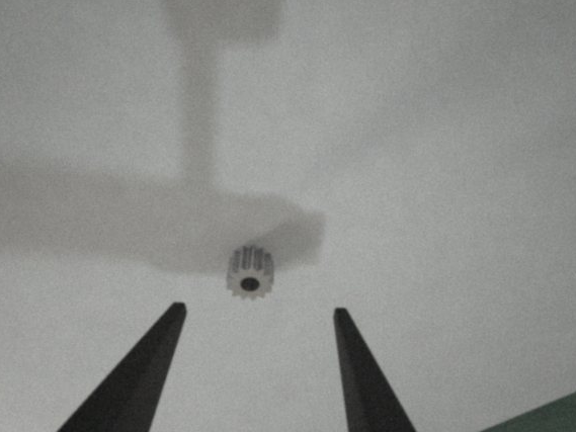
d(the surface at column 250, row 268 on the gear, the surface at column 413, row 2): 14.7cm
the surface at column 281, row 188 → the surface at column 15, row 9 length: 13.3cm
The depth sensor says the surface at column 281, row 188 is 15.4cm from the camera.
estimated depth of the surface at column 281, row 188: 15.4cm
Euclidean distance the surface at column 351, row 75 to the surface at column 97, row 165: 13.6cm
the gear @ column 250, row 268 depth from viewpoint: 15.7cm
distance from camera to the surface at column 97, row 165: 13.9cm
